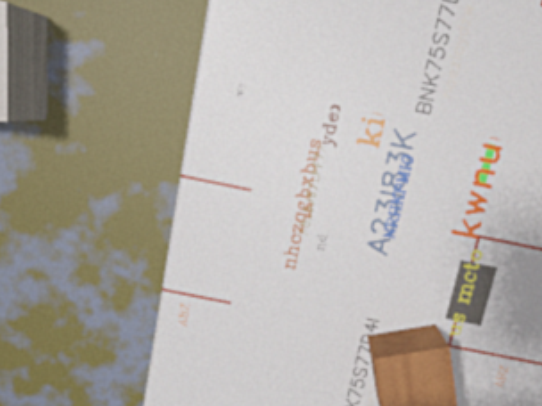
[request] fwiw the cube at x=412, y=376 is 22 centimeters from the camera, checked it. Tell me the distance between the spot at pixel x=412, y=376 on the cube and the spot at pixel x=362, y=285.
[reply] 3.7 centimeters
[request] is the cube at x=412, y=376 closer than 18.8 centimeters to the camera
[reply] no
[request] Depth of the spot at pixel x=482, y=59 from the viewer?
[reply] 23 centimeters
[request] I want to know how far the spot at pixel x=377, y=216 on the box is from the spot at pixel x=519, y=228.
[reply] 4.9 centimeters
